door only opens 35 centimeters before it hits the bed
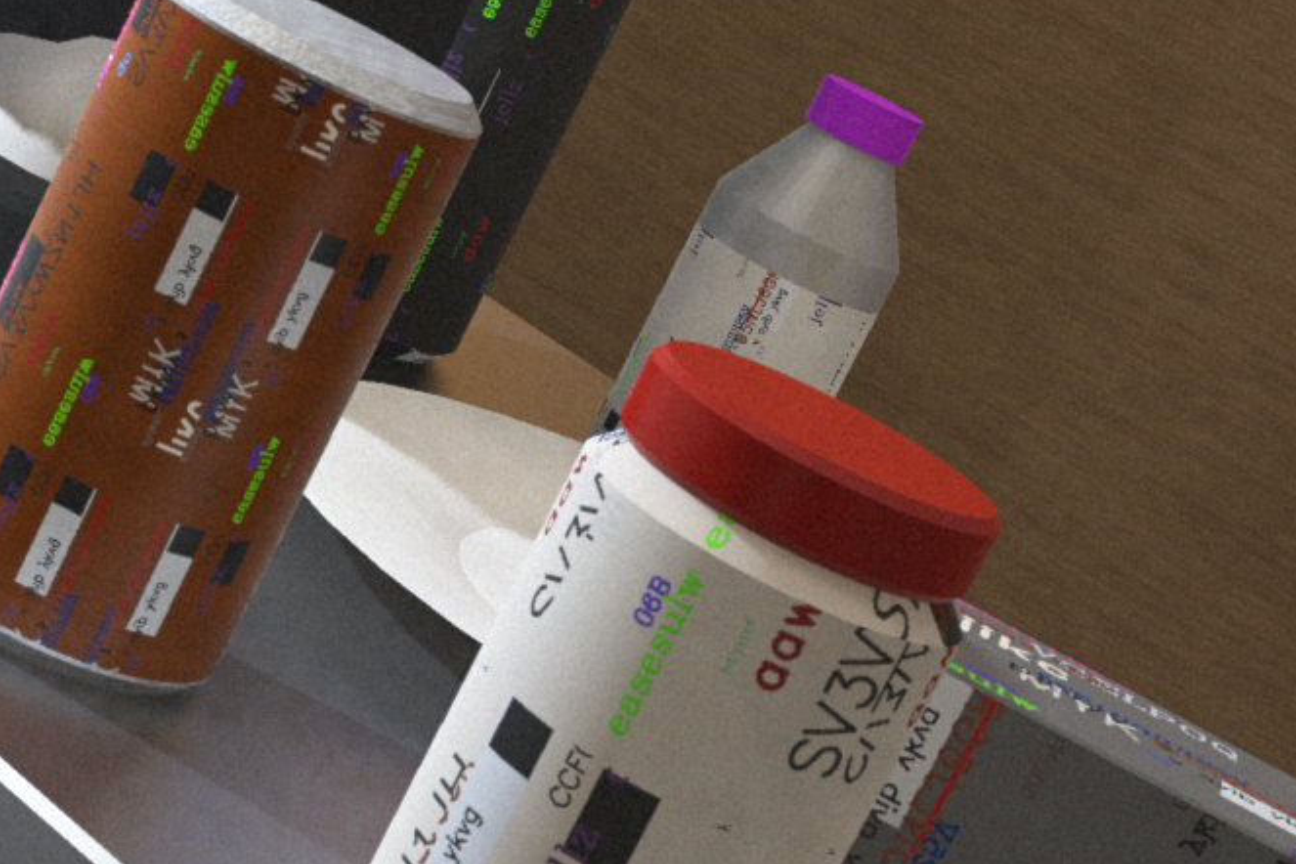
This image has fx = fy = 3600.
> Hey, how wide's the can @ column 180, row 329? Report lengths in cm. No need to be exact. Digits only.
6
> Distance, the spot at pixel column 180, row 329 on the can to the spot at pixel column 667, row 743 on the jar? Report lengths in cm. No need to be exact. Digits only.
14
